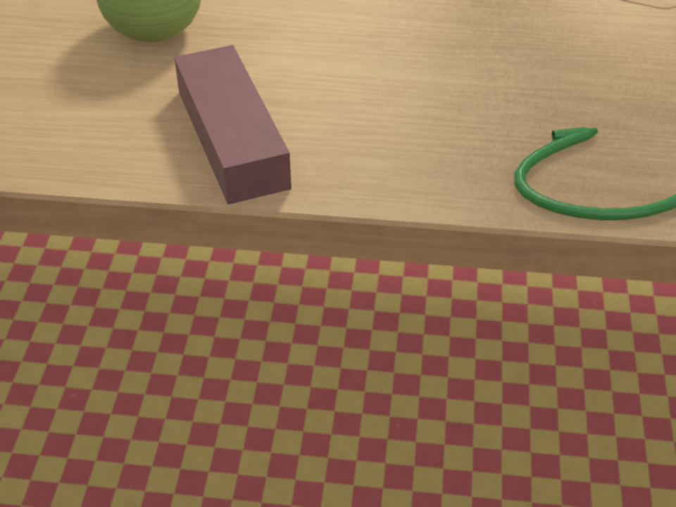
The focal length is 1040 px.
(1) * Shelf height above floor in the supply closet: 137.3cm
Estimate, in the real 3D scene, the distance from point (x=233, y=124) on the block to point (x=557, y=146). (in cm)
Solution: 17.2cm
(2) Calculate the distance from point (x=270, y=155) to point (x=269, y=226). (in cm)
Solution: ~3.7cm
